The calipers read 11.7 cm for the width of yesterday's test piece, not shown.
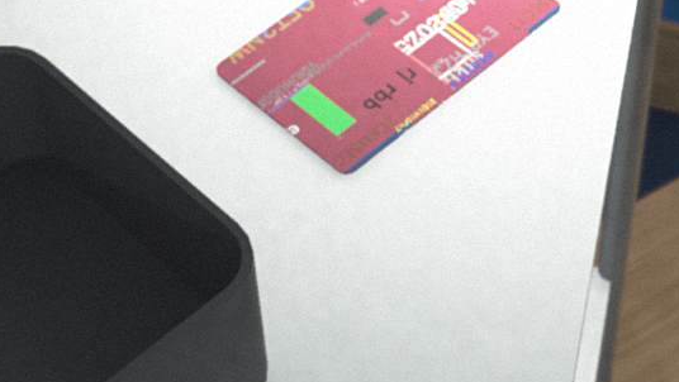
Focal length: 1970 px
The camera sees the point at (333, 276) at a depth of 50.3 cm.
